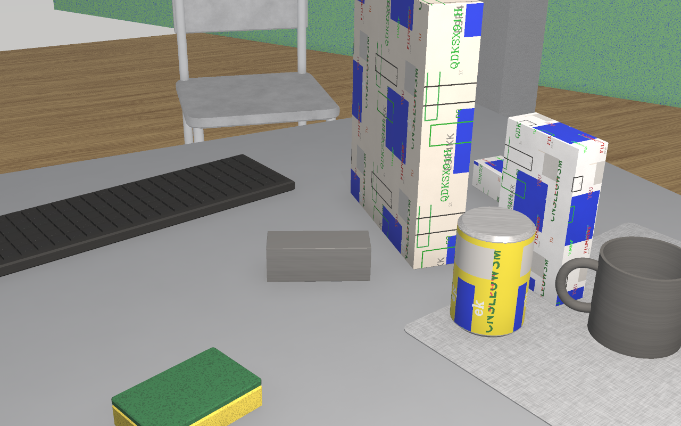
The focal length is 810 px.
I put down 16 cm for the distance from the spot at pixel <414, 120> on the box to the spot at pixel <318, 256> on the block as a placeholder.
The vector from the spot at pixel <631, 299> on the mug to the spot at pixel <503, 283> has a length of 12 cm.
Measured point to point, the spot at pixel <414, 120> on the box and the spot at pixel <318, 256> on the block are 18 cm apart.
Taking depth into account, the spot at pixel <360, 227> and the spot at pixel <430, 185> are 16 cm apart.
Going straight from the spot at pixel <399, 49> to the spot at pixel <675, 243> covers 42 cm.
